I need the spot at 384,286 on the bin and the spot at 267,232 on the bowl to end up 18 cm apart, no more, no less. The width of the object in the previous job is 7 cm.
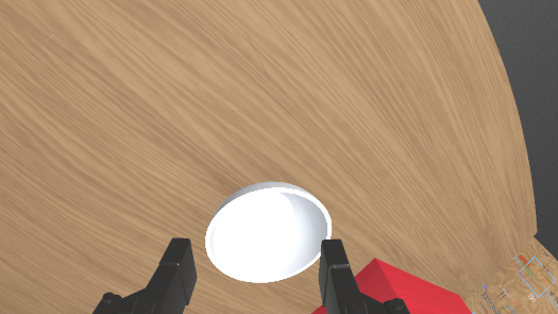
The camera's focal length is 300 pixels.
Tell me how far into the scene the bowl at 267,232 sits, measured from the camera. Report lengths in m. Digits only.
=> 0.234
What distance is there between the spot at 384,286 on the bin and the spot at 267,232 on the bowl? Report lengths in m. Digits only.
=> 0.129
